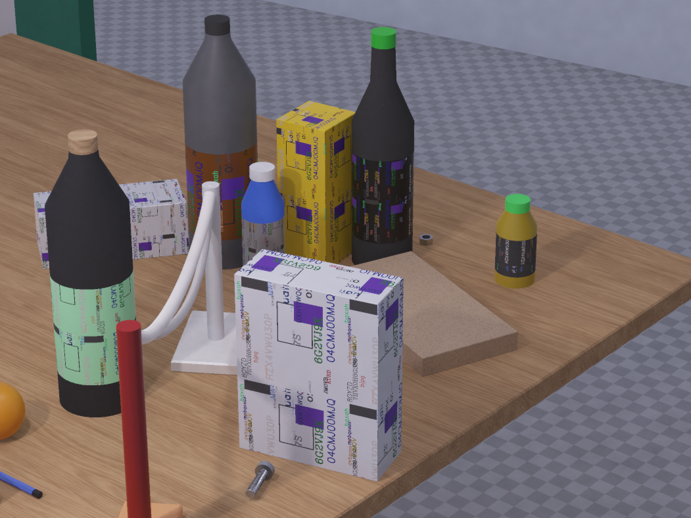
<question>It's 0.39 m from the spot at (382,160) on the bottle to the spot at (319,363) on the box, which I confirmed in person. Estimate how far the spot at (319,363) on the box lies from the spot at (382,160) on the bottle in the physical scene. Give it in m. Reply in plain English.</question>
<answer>Straight-line distance, the spot at (382,160) on the bottle to the spot at (319,363) on the box: 0.39 m.</answer>
